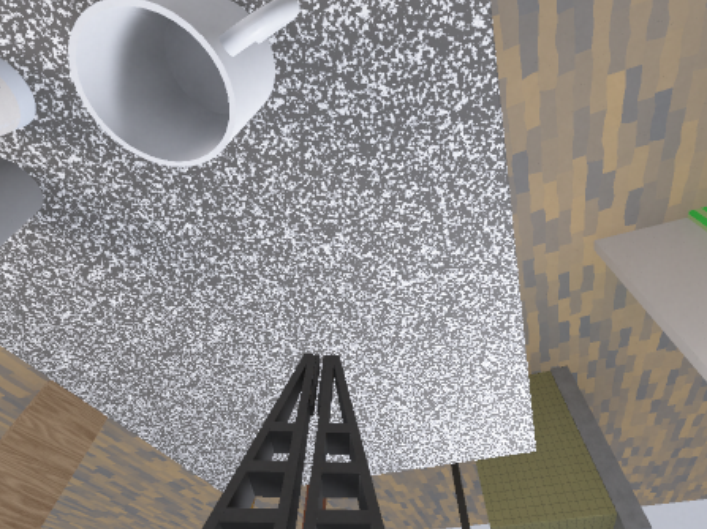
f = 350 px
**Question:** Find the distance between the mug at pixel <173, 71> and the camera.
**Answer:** Approx. 0.251 metres.

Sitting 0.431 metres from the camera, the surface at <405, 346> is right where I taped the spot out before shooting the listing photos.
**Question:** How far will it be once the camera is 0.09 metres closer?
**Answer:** 0.341 metres.

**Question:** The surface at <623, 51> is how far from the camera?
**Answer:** Approx. 1.001 metres.

